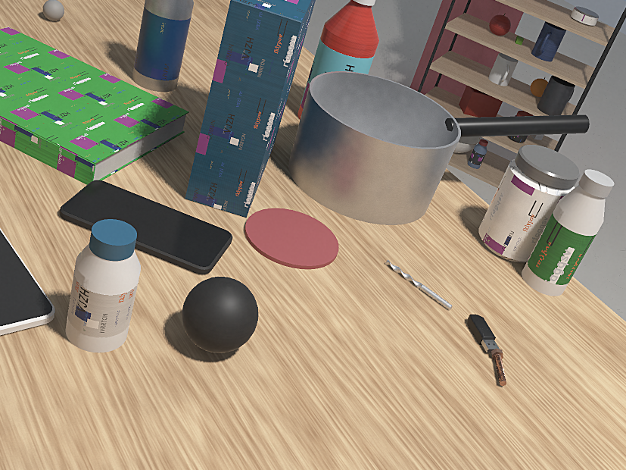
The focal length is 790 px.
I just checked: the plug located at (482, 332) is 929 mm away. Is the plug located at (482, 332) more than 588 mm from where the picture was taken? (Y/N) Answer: Y.
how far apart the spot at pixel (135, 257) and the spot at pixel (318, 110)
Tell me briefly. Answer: I get 417 mm.
